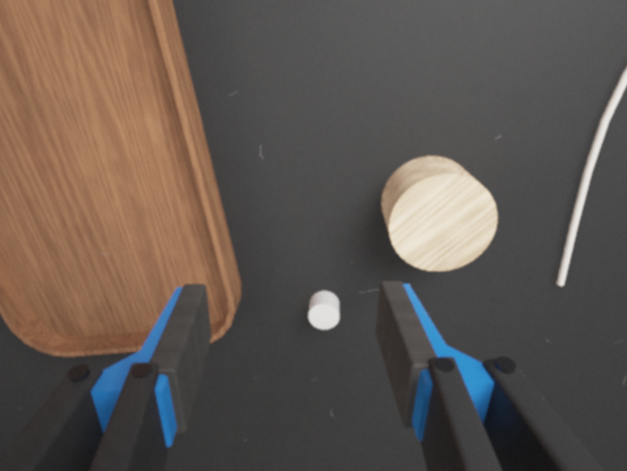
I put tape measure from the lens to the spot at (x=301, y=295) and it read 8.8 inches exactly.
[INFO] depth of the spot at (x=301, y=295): 8.8 inches
